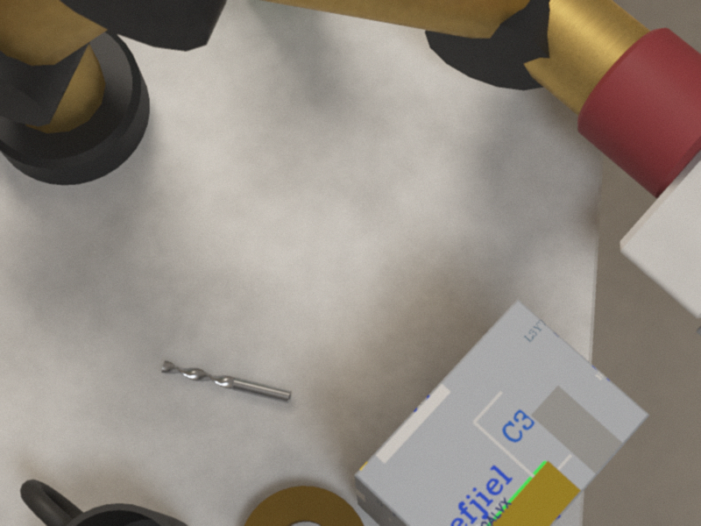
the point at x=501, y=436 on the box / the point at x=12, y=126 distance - 33.1 cm
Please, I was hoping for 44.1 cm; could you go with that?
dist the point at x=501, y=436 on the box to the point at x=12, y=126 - 33.1 cm
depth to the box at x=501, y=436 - 43.9 cm
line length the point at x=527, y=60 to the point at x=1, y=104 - 25.5 cm
